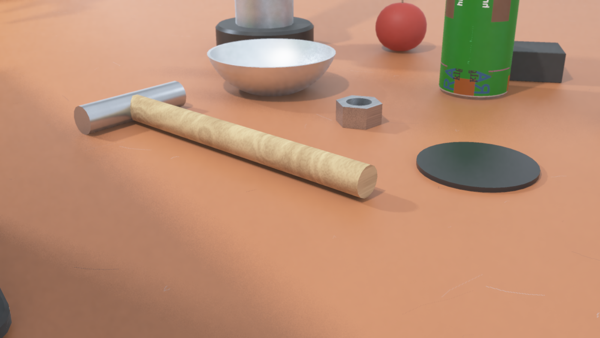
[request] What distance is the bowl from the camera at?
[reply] about 77.3cm
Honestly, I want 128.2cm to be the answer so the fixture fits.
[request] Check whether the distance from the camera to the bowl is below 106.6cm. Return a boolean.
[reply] true
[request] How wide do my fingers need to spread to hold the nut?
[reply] about 4.2cm
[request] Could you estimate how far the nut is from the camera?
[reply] about 59.5cm
